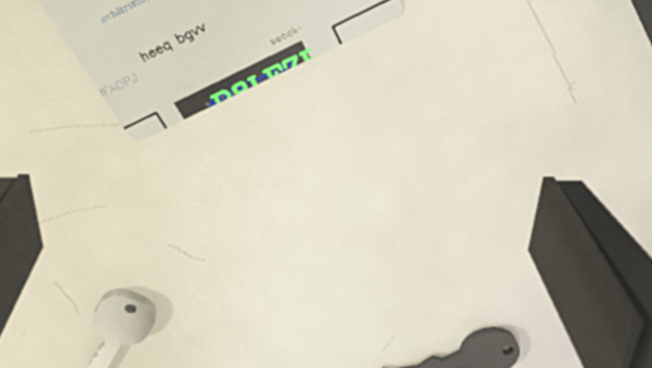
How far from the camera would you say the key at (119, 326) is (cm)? 24
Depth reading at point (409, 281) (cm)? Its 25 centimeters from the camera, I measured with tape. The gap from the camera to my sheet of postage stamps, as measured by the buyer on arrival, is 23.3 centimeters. 25
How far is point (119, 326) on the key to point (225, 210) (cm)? 5.7
